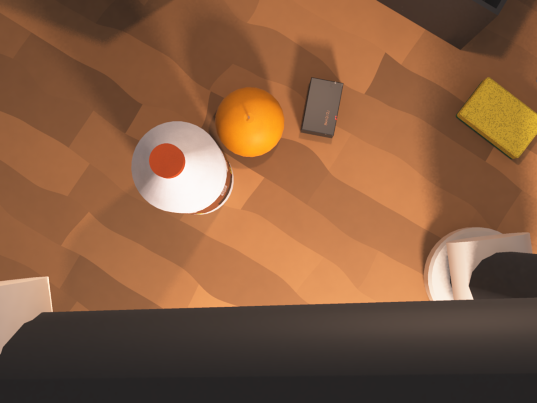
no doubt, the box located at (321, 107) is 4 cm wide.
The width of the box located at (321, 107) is 4 cm.
